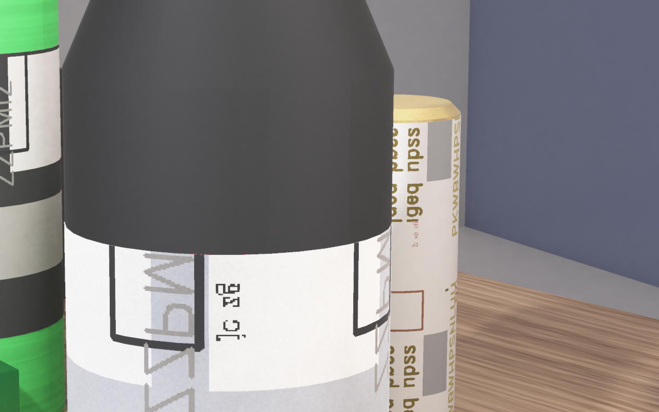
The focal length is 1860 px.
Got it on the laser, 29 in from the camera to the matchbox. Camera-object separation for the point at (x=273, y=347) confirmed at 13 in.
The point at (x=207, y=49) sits 13 in from the camera.
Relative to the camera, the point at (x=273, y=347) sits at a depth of 13 in.
